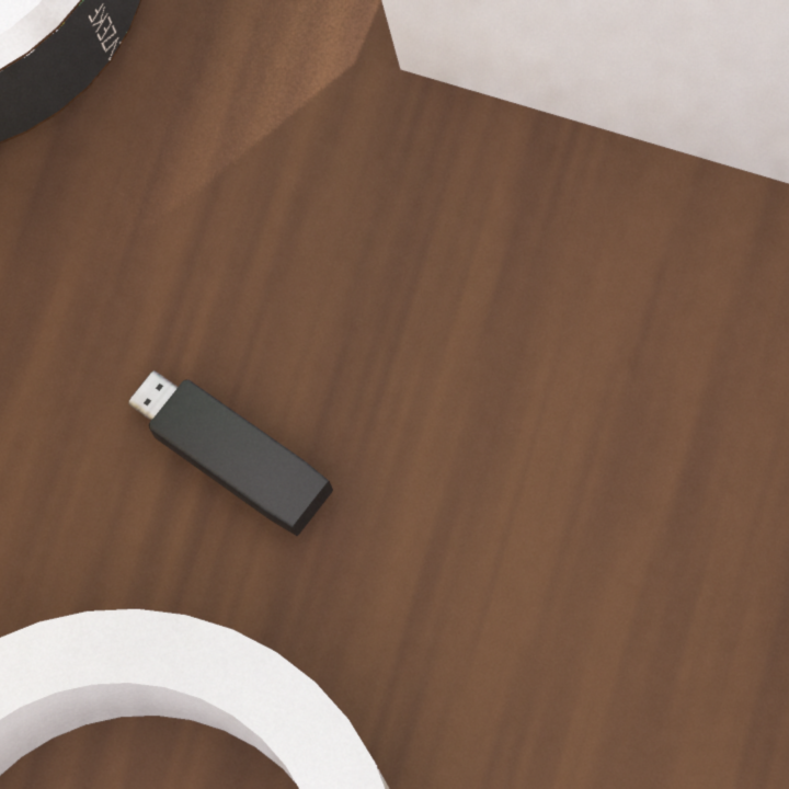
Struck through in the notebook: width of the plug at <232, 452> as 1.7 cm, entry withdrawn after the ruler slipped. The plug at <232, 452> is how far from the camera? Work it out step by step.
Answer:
Physical span ≈ 1.3 cm
Opposite edges: (209, 475), (248, 421)
Span in pixels = √((248 − 209)² + (475 − 421)²) = 67 px
Focal length ≈ 3000 px
Depth = focal length × physical span / span in pixels = 3000 × 1.3 / 67 = 58.2 cm
